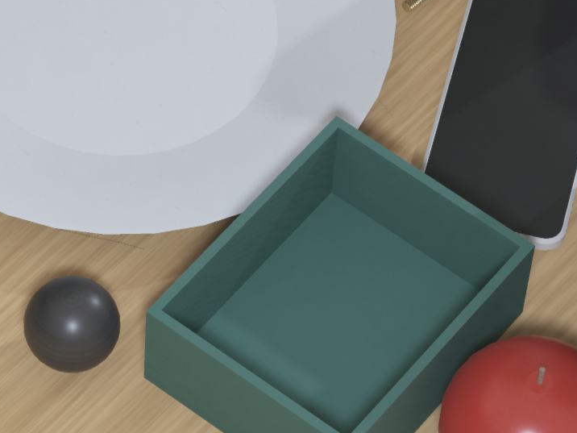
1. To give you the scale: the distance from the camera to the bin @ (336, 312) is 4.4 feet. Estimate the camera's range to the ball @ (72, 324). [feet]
The camera is 4.3 feet from the ball @ (72, 324).
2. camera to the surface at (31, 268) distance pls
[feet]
4.4 feet.
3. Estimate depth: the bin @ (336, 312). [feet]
4.4 feet, going by the figure you gave.
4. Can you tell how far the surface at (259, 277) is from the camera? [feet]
4.4 feet.
